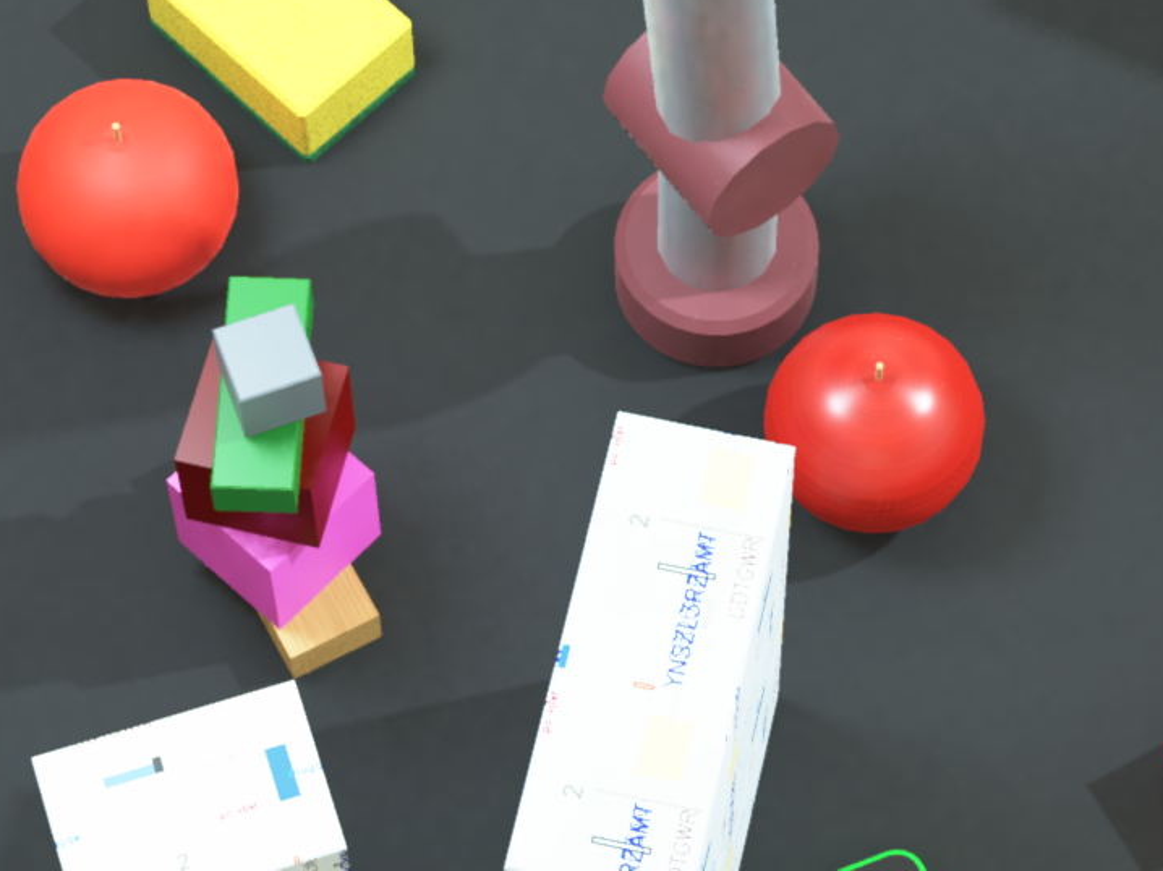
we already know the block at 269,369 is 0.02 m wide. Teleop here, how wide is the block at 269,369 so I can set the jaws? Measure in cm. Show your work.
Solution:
Actual size ~ 2.0 cm (from the question)
No estimate is needed, so the answer is 2.0 cm.
